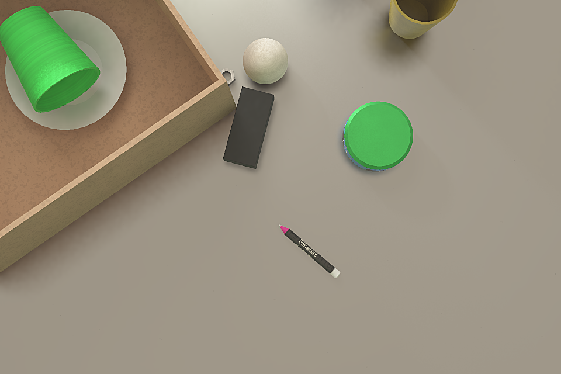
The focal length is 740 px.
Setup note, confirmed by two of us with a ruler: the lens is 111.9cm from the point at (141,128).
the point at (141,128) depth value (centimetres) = 111.9
